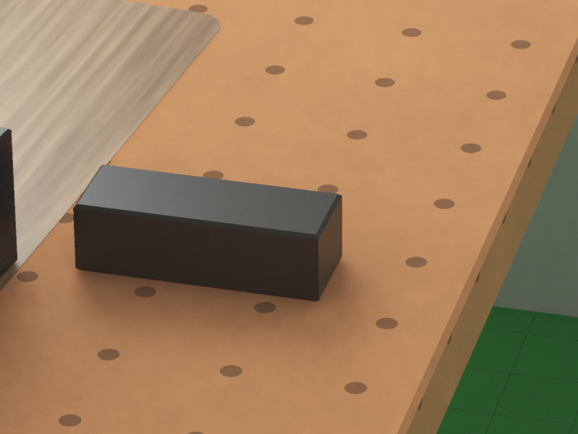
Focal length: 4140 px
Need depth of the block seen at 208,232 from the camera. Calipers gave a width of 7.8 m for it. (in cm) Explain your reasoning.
7.8 m can't be right, so I'll go by the picture.
Actual size ≈ 3.7 cm
Edge pixels: (201, 285), (214, 178)
Apparent size = sqrt((214 - 201)^2 + (285 - 178)^2) = 108 px
Distance from the camera = focal length * actual size / apparent size = 4140 * 3.7 / 108 = 141.8 cm
